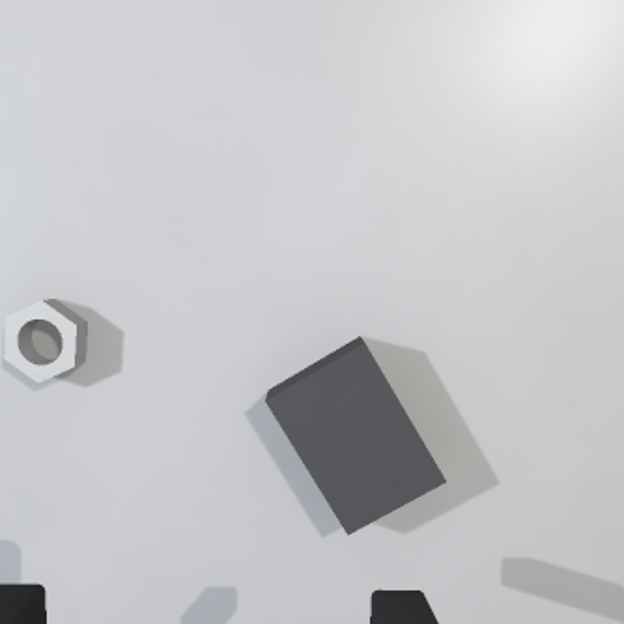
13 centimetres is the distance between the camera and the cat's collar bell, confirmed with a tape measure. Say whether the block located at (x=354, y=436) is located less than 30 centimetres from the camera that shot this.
Yes.
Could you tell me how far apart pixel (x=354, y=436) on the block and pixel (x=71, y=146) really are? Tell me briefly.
Roughly 14 centimetres.
